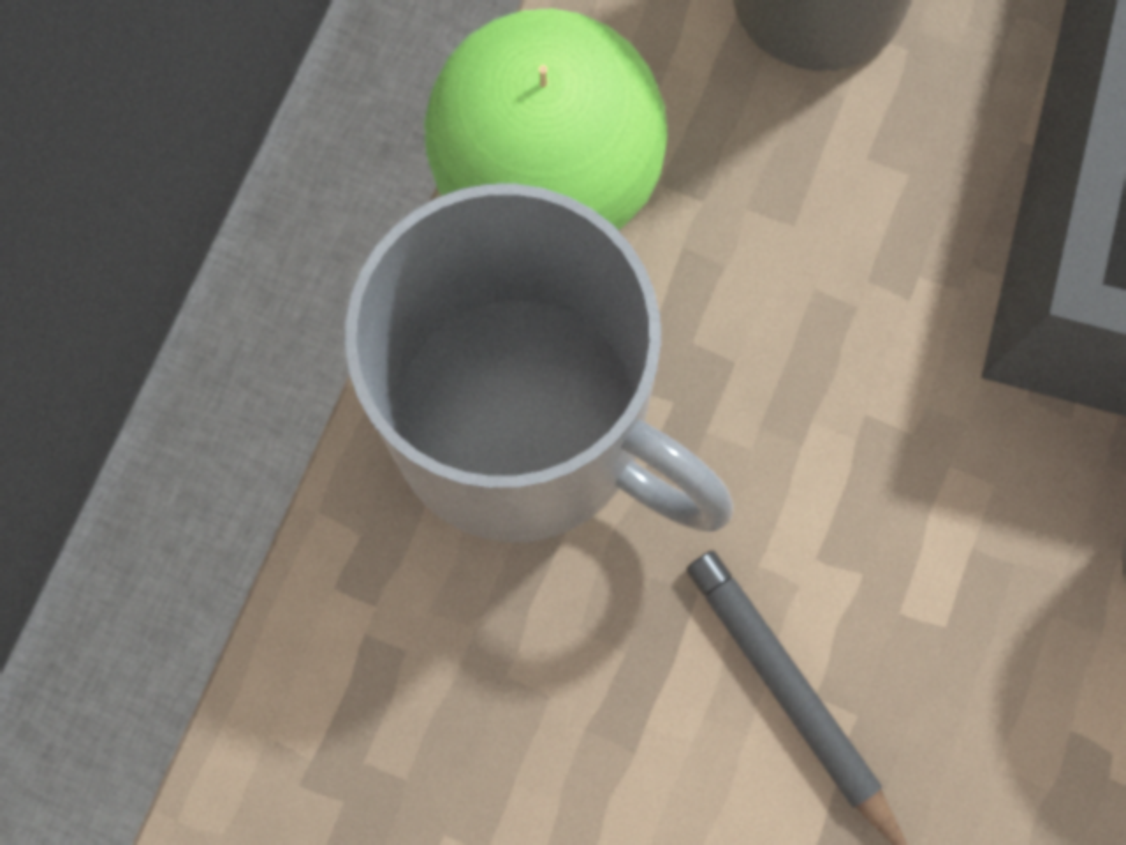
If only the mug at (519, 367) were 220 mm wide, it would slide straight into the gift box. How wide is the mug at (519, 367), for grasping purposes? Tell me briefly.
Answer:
81 mm
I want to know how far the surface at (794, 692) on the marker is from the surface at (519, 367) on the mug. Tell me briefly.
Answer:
Straight line: 142 mm.
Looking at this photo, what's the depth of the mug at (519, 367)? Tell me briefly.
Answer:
Its depth is about 503 mm.
